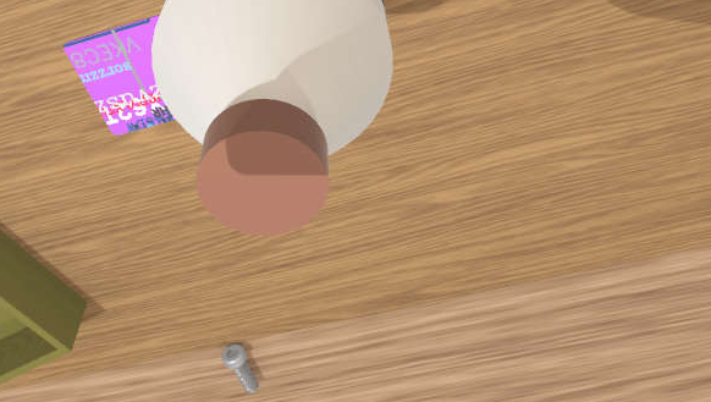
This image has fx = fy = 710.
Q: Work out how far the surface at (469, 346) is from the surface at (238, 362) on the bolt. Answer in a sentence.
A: They're about 0.152 m apart.
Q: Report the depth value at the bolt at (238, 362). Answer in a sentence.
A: It's 0.455 m away.
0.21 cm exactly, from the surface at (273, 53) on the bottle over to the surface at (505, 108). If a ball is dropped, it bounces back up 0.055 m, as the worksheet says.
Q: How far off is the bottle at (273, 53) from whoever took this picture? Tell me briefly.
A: Depth: 0.17 m.
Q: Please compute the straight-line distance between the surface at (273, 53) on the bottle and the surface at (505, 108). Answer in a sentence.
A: Roughly 0.212 m. The 0.21 cm figure must have the wrong number or unit.
